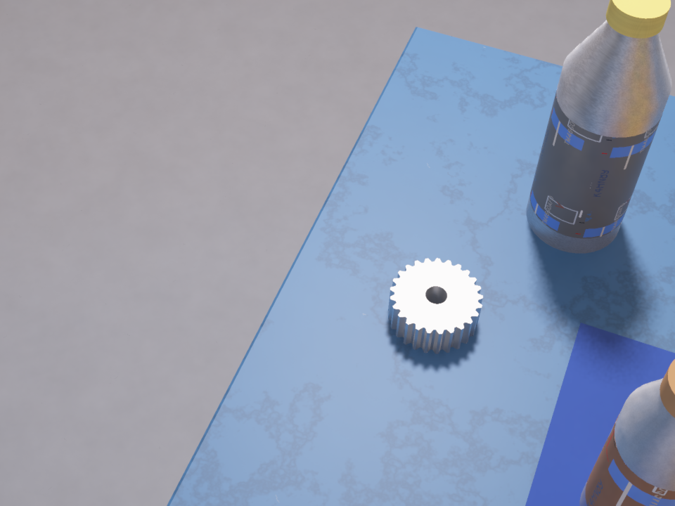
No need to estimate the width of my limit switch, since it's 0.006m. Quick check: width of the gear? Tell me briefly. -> 0.053m, roughly.
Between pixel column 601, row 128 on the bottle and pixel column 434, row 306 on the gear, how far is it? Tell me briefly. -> My estimate is 0.135m.
